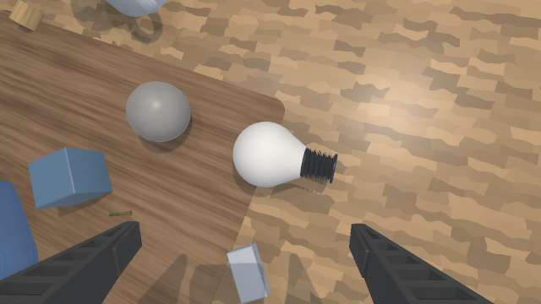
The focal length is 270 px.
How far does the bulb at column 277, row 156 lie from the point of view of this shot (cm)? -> 20.7 cm.
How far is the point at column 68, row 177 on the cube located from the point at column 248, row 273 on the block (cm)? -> 18.7 cm.
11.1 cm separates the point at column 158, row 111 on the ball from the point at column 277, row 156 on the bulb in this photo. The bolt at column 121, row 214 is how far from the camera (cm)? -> 28.4 cm.
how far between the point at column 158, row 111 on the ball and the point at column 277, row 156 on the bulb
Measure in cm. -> 11.1 cm.
